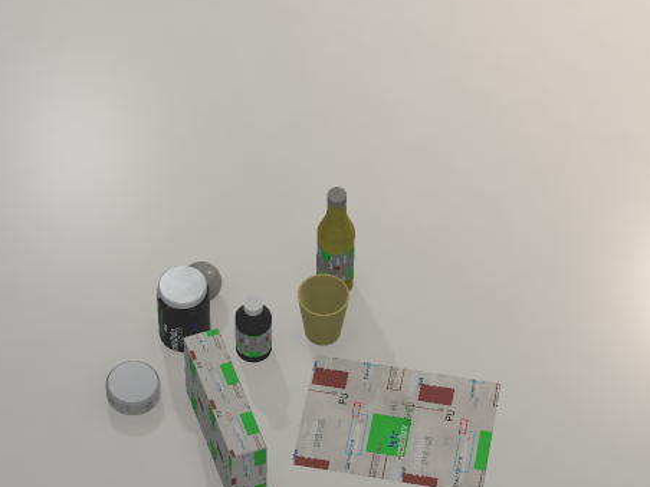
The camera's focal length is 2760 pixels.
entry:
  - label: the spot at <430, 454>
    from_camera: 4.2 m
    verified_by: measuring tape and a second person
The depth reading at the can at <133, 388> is 4.22 m.
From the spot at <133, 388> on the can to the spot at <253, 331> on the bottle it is 0.2 m.
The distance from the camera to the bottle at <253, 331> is 4.23 m.
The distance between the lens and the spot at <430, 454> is 4.2 m.
